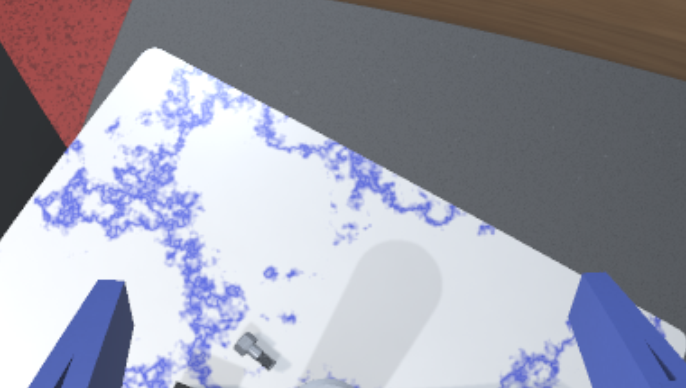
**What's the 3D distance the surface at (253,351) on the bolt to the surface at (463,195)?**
It comes to 21.7 cm.

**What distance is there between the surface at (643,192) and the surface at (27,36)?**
140.1 cm or so.

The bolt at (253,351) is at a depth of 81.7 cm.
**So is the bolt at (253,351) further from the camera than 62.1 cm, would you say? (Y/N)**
Y

